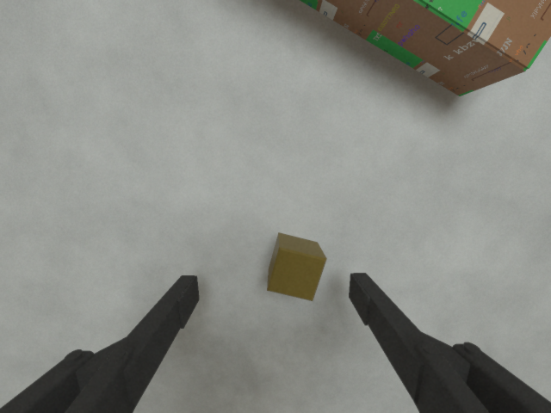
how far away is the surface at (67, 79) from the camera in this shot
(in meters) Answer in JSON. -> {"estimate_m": 0.128}
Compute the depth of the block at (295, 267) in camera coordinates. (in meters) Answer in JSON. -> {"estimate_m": 0.121}
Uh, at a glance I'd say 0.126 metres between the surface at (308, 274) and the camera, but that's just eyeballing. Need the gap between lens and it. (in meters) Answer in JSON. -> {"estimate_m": 0.122}
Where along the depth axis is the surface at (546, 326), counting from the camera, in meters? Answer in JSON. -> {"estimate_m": 0.163}
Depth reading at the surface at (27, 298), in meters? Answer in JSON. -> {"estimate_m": 0.158}
